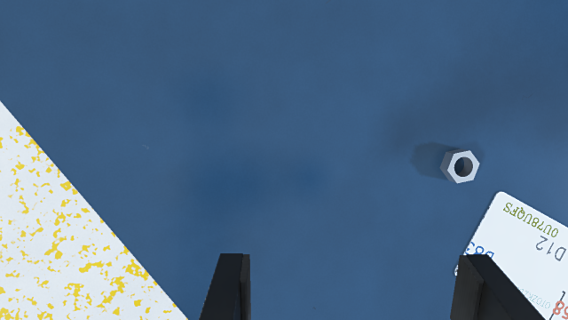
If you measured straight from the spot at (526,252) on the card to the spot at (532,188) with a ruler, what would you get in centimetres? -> Approx. 3.8 cm.
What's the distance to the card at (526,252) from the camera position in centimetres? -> Approx. 26.2 cm.
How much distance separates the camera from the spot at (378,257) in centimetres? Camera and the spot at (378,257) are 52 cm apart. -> 52 cm.
